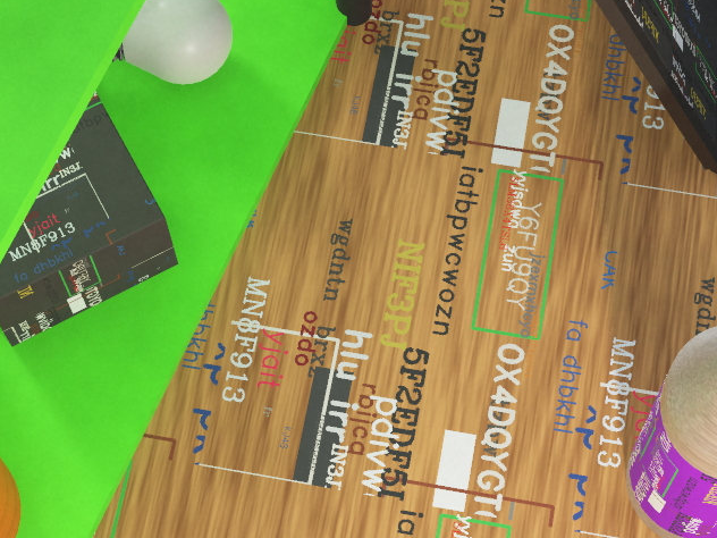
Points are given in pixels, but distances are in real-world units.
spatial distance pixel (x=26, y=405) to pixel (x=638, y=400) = 0.32 meters
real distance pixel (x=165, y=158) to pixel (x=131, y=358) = 0.12 meters
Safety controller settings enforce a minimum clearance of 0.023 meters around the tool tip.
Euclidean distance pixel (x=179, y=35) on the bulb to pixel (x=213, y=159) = 0.07 meters
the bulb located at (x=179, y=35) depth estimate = 0.93 meters
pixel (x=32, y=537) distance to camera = 0.88 meters
